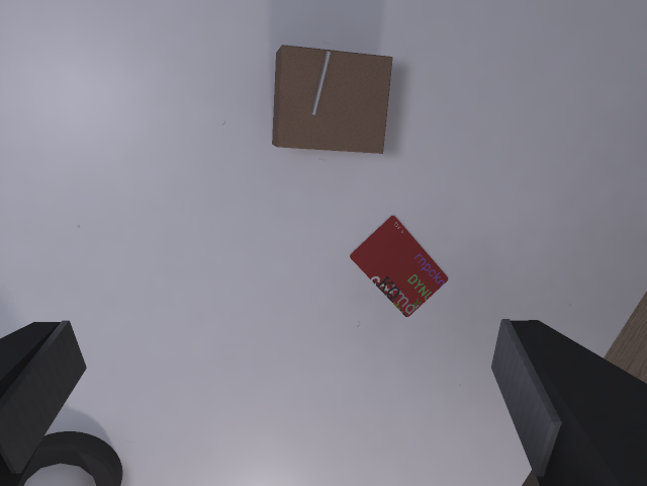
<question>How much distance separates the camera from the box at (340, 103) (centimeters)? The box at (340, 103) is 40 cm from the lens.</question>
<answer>40 centimeters</answer>
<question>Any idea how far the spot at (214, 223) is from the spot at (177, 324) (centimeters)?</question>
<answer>11.1 centimeters</answer>
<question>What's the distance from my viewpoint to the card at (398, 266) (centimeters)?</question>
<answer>50.3 centimeters</answer>
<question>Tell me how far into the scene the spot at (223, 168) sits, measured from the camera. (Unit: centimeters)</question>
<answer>44.3 centimeters</answer>
